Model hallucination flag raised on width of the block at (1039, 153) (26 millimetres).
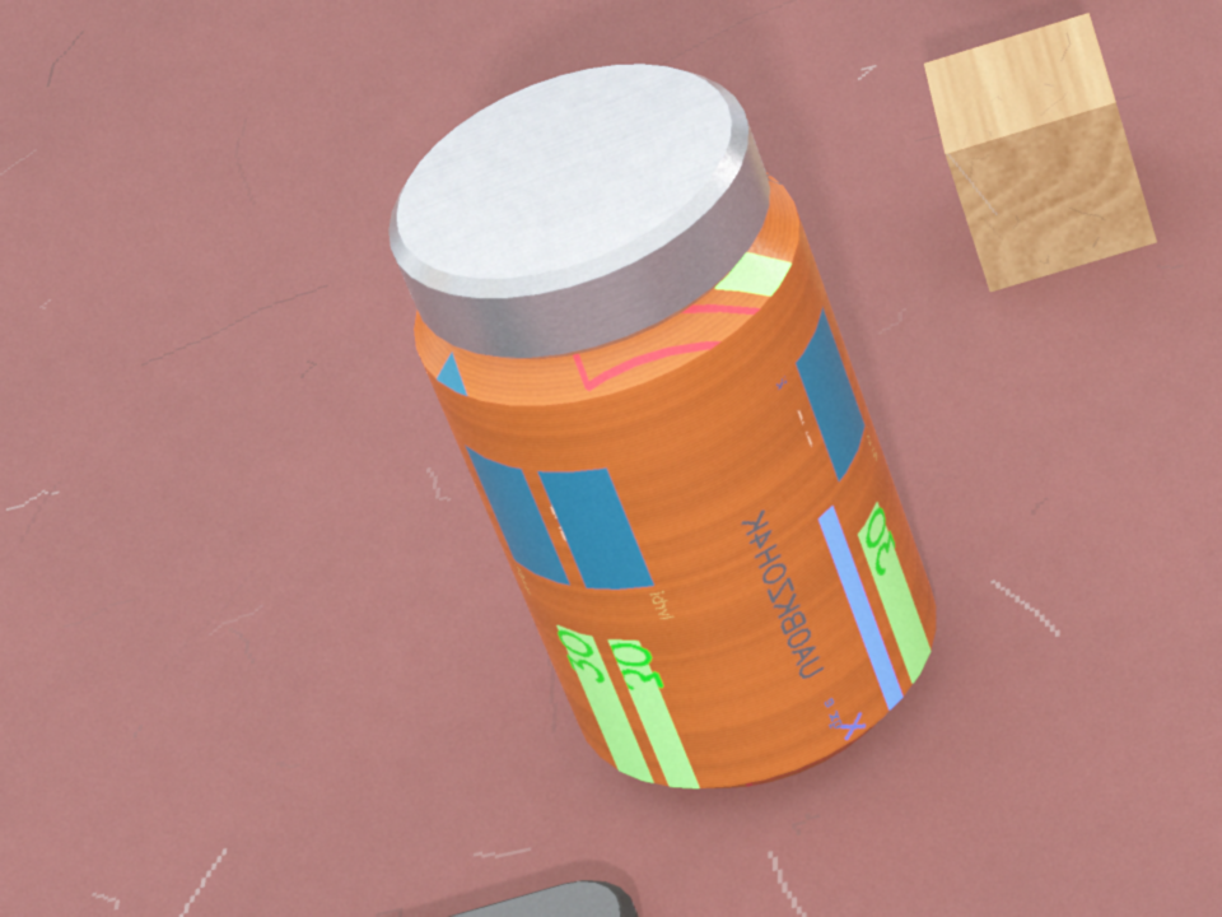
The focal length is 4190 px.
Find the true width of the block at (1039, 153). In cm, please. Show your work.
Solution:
Distance: about 72.0 cm
Opposite edges: (954, 178), (1123, 127)
Apparent size = sqrt((1123 - 954)^2 + (178 - 127)^2) = 177 px
Actual size = distance * apparent size / focal length = 72.0 * 177 / 4190 = 3.0 cm
